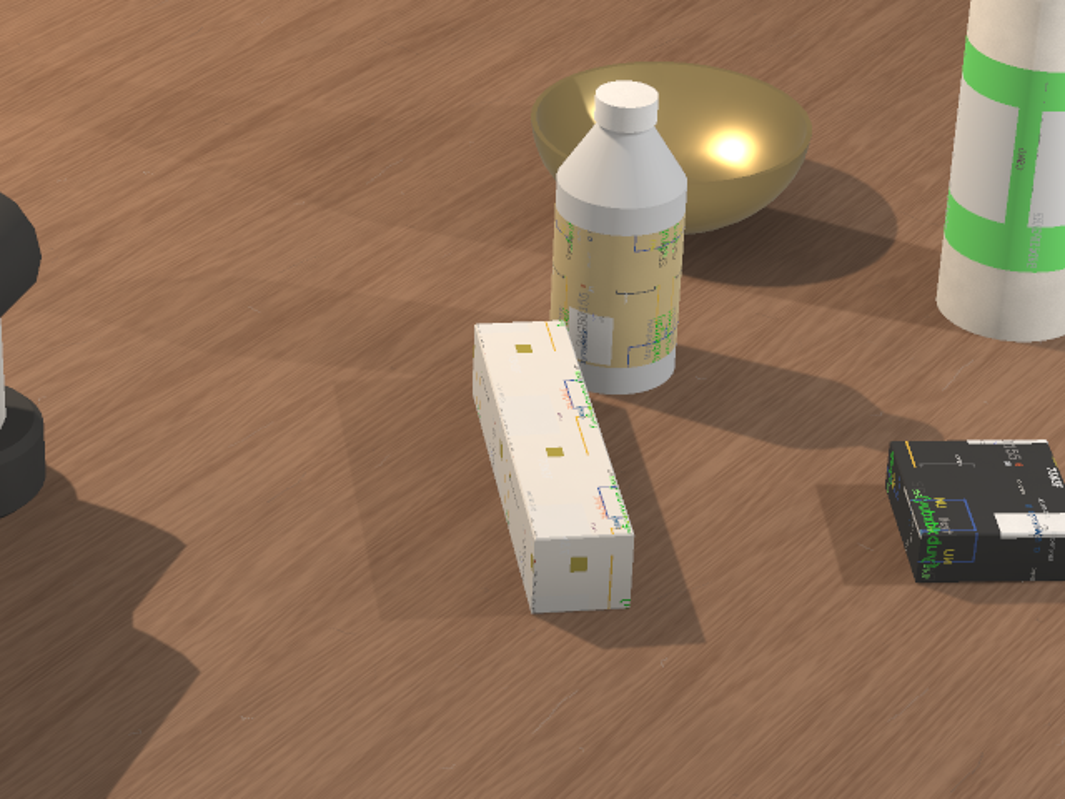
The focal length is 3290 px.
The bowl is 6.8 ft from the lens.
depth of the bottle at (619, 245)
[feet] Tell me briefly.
The bottle at (619, 245) has a depth from the camera of 5.8 ft.

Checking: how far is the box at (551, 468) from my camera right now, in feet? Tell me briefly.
In camera coordinates, the box at (551, 468) has a depth of 5.5 ft.

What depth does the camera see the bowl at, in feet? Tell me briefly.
The camera sees the bowl at a depth of 6.8 ft.

